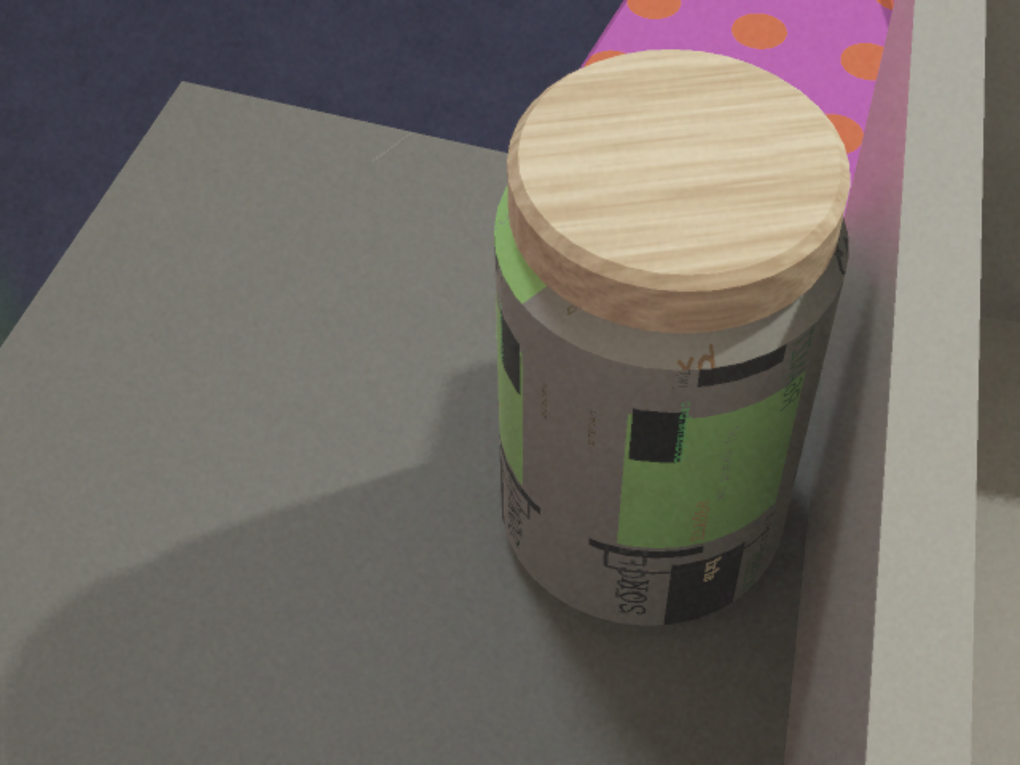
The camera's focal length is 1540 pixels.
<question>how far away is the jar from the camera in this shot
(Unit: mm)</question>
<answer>Approx. 267 millimetres</answer>
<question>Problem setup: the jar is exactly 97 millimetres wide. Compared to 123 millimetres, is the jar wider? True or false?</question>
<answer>False</answer>
